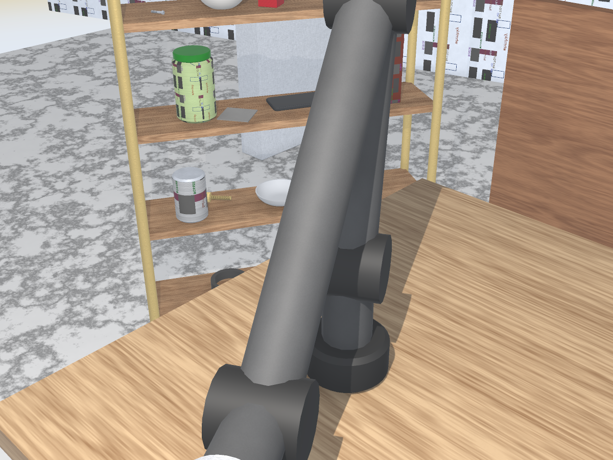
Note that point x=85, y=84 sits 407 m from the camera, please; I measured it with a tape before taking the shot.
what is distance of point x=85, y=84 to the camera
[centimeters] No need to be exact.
That 407 m doesn't fit this picture. I'd estimate 407 cm.
